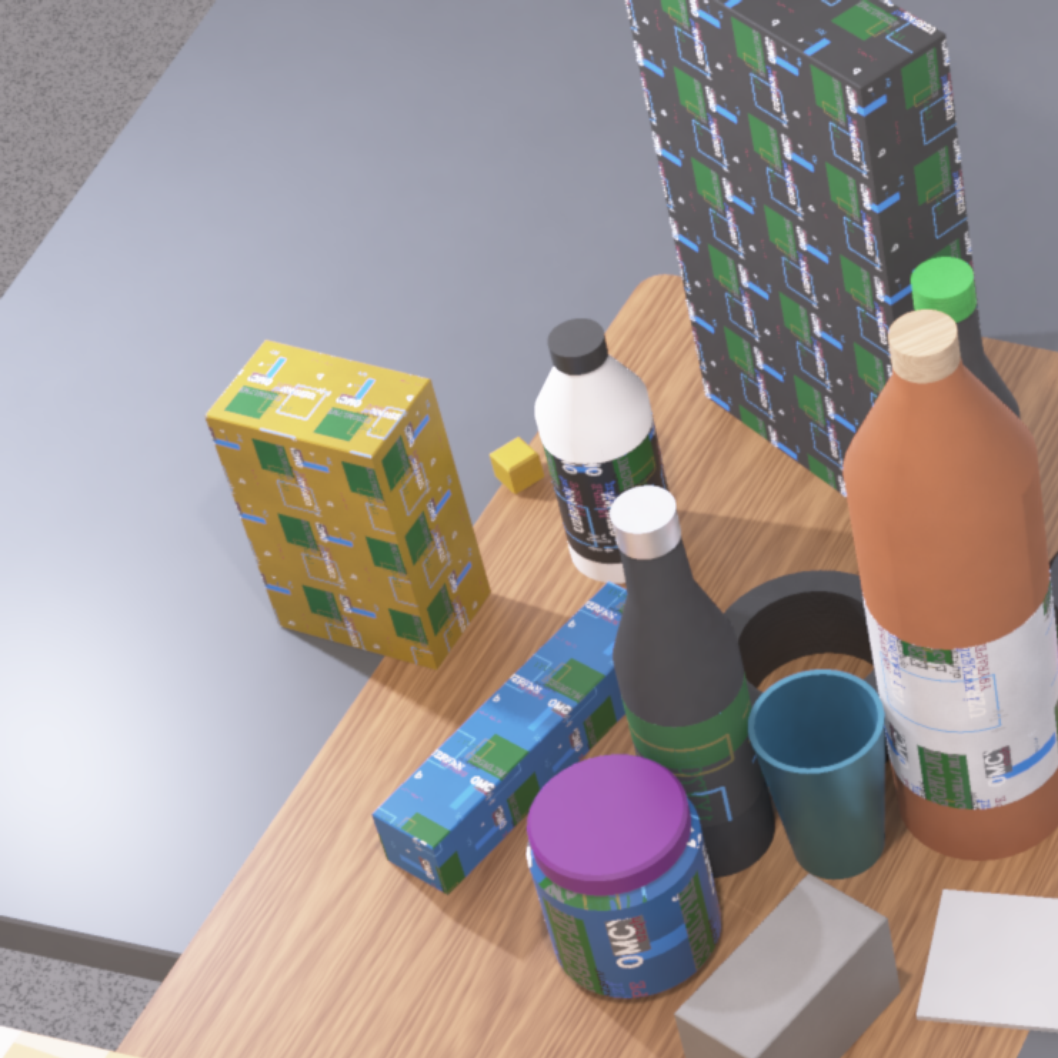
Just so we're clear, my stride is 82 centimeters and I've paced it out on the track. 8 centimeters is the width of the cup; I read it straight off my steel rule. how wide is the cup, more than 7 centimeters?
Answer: yep
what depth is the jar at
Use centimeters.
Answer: Depth: 206 centimeters.
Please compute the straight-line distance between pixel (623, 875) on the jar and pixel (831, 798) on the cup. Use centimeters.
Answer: Straight line: 15 centimeters.
